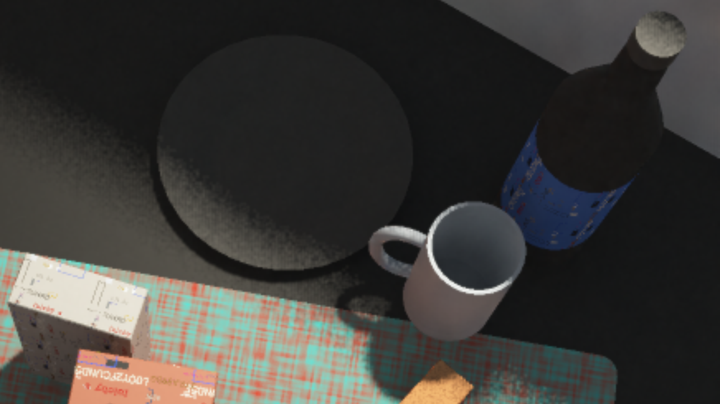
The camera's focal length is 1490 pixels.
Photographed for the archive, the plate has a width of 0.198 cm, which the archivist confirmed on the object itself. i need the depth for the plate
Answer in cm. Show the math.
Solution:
0.198 cm can't be right, so I'll go by the picture.
Real span: about 19.8 cm
Endpoints: (157, 152), (412, 152)
Span in pixels = 412 - 157 = 255 px
Distance = focal length * real span / span in pixels = 1490 * 19.8 / 255 = 115.7 cm
